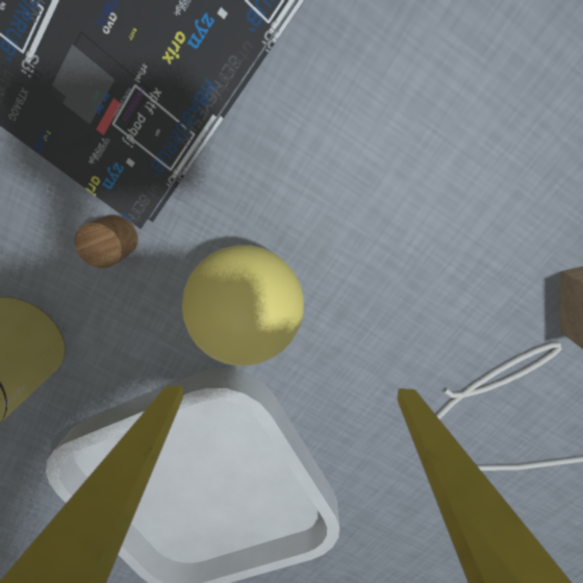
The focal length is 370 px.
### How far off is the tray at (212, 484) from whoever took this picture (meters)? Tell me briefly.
That's 0.253 m.

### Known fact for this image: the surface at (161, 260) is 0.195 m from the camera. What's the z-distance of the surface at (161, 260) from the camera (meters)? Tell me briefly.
0.195 m from the camera.

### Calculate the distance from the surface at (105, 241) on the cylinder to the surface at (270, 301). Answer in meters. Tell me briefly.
0.084 m

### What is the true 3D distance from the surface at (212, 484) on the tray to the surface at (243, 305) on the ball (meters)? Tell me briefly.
0.17 m

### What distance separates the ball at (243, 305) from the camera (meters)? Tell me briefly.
Depth: 0.145 m.

